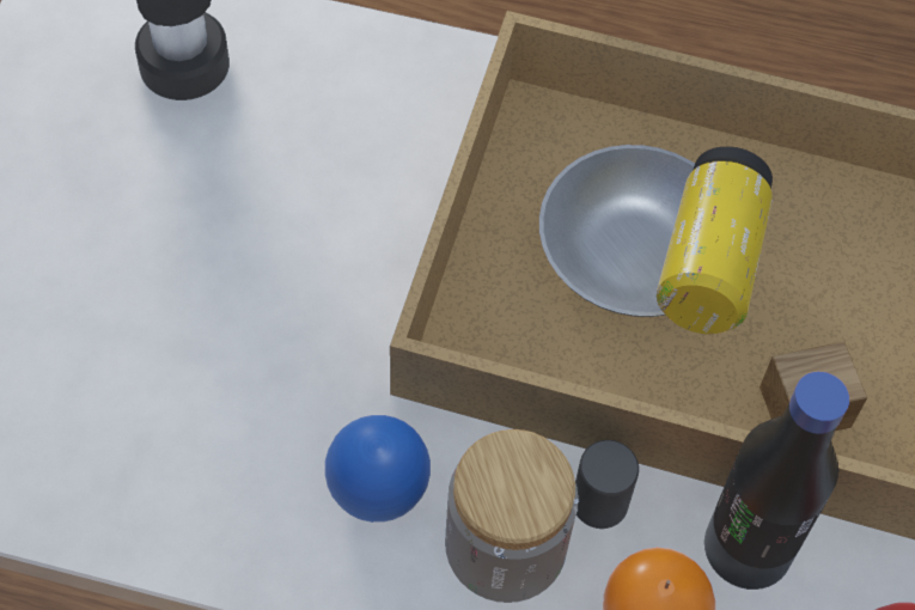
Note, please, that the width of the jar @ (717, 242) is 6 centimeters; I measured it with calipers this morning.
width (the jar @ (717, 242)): 6 centimeters
